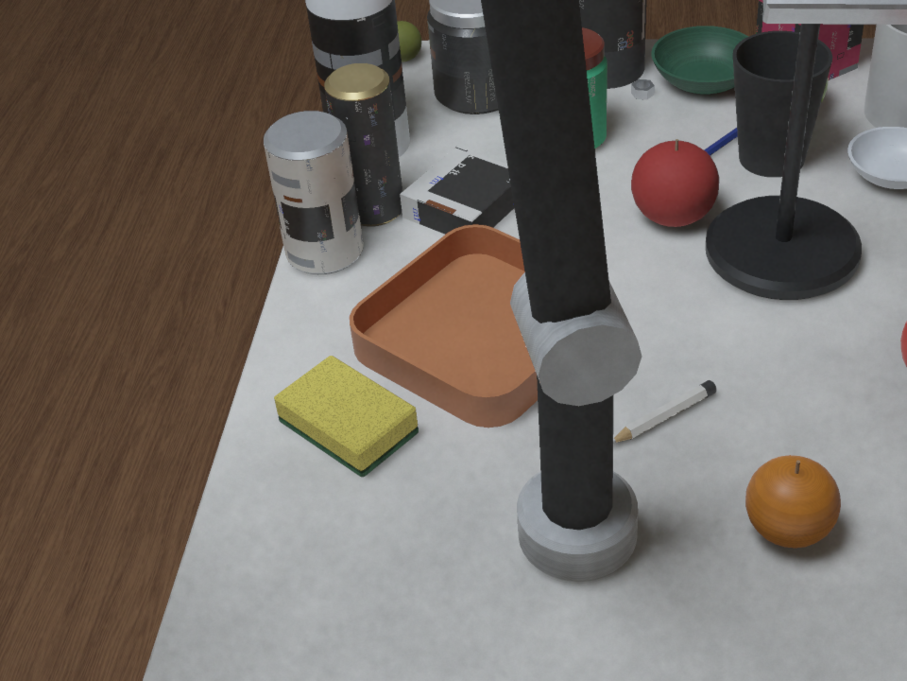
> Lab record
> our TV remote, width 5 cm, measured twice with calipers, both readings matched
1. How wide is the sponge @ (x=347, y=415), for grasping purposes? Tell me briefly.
Looks like 6.3 cm.
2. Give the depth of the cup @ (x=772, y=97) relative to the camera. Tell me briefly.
Around 112.9 cm.
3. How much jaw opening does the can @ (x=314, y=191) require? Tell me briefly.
Maybe 6.4 cm.
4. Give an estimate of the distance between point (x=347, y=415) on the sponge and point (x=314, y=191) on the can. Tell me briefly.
About 20.1 cm.
